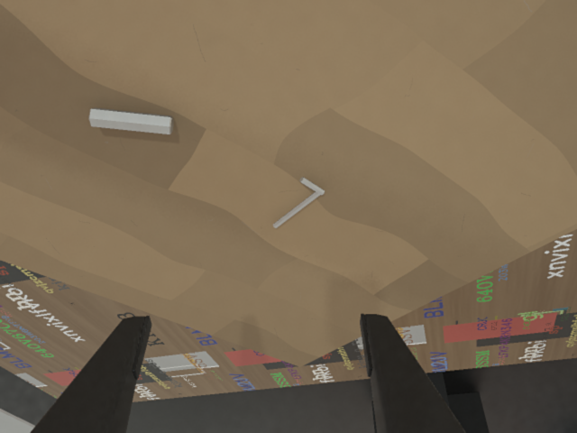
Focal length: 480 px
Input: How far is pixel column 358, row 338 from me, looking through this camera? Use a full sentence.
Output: The range from the camera to pixel column 358, row 338 is 40 centimeters.
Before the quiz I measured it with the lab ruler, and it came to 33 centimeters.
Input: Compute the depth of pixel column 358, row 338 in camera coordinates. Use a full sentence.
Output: The camera depth at pixel column 358, row 338 is 33 centimeters.
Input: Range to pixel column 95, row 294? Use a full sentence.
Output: Seen from the camera, pixel column 95, row 294 lies at a depth of 29 centimeters.
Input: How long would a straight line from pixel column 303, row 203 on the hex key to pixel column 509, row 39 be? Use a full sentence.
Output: Pixel column 303, row 203 on the hex key and pixel column 509, row 39 are 11 centimeters apart.
